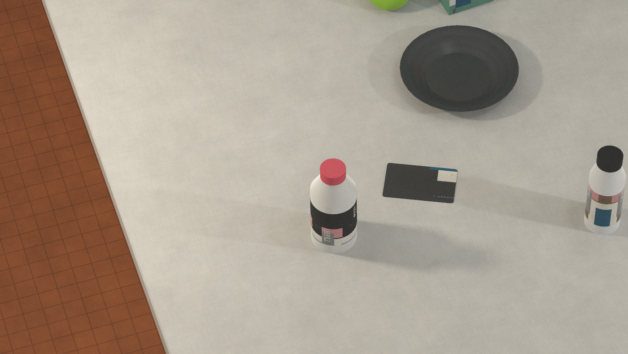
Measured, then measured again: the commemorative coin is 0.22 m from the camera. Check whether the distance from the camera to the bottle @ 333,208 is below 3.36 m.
Yep

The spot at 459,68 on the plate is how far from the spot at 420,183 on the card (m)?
They're about 0.19 m apart.

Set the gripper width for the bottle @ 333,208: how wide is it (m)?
Somewhere near 0.05 m.

